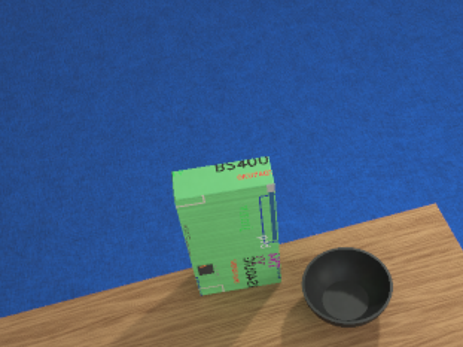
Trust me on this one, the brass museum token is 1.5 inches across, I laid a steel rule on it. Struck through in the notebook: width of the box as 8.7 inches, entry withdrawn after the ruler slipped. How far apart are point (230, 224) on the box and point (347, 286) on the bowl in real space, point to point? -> Around 6.8 inches.
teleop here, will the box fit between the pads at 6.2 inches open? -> Yes.
